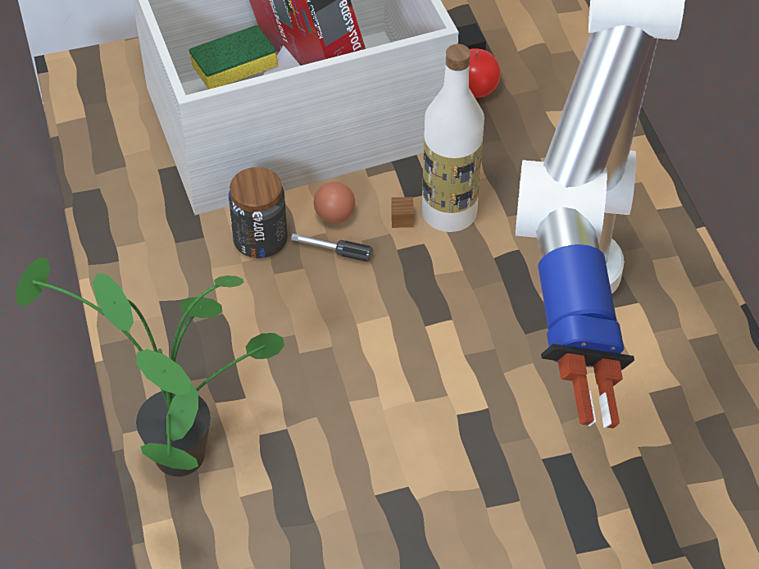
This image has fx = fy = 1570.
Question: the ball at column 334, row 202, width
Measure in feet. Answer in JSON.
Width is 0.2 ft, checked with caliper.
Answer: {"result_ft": 0.2}

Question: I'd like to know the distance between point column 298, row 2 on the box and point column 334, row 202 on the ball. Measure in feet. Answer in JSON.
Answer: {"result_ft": 1}

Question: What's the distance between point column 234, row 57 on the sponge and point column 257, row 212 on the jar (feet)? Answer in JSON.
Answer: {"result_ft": 0.9}

